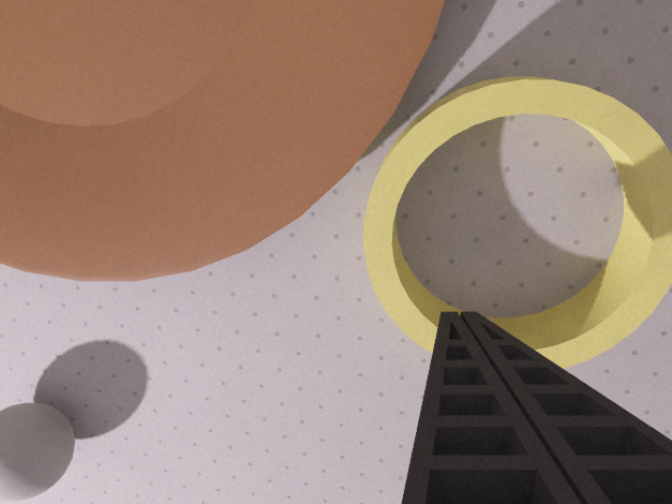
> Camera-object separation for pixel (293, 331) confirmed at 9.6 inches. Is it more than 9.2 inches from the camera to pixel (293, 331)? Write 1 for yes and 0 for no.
1
